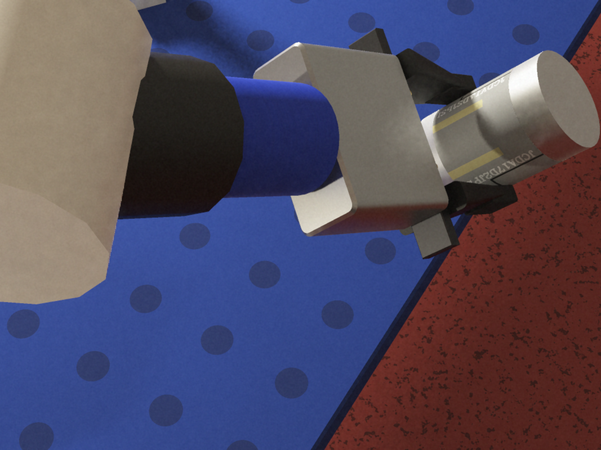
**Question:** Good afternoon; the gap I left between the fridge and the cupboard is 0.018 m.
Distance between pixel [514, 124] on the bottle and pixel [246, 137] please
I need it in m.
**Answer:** about 0.159 m

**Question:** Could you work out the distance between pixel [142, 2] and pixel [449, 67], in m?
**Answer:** about 0.227 m

